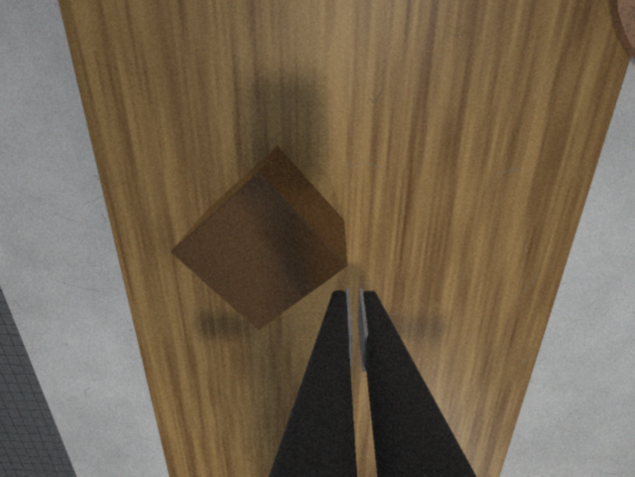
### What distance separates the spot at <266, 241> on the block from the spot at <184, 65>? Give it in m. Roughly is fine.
0.08 metres

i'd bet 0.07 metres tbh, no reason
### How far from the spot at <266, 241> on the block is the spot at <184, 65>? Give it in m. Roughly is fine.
0.08 metres

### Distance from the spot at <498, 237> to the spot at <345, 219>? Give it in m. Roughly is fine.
0.07 metres

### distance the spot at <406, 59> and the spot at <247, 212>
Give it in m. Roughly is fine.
0.09 metres

